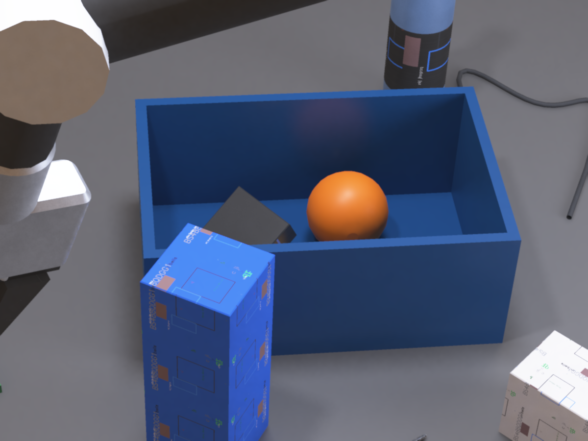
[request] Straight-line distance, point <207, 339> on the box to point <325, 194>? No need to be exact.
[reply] 0.29 metres or so.
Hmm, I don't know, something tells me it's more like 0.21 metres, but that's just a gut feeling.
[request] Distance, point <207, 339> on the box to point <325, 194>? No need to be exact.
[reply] Close to 0.29 metres.
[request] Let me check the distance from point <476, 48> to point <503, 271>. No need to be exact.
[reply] Roughly 0.43 metres.
